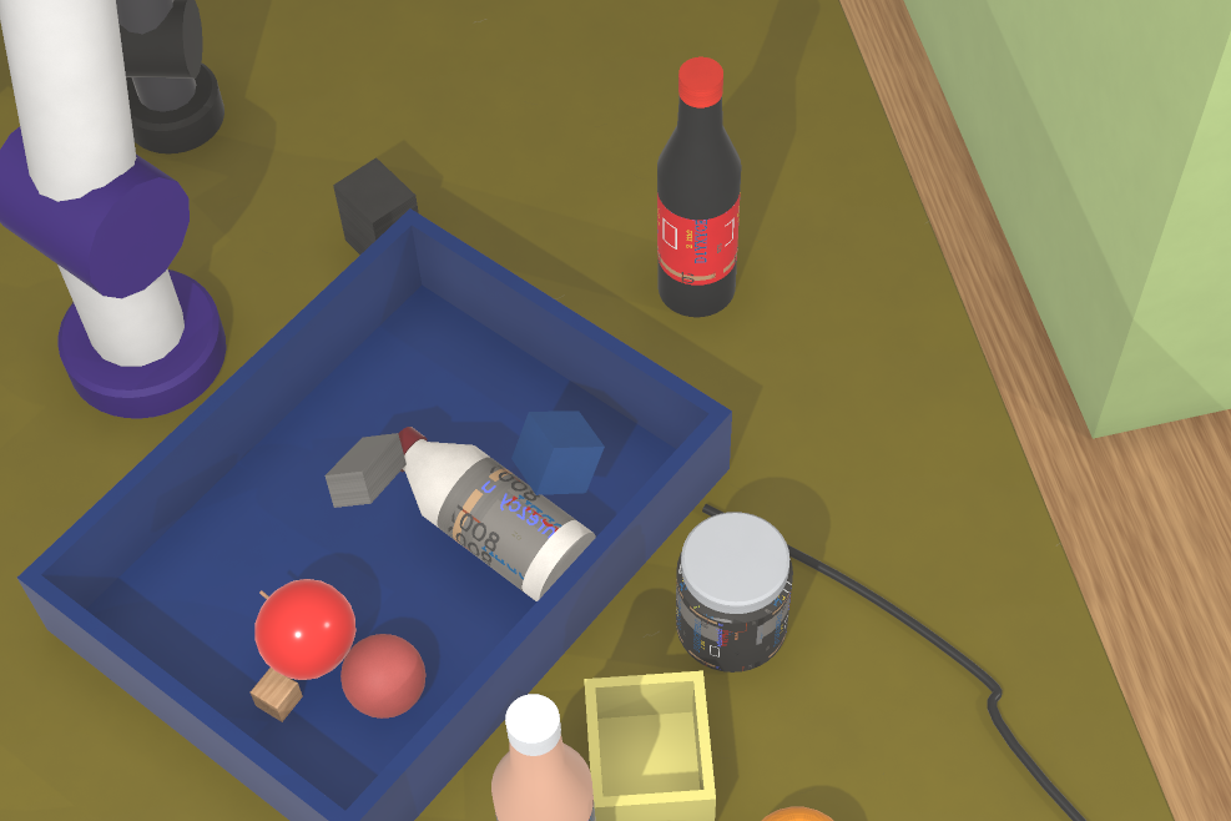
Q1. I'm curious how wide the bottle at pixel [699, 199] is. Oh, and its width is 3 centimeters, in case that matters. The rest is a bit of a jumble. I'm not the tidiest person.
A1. 3 centimeters.

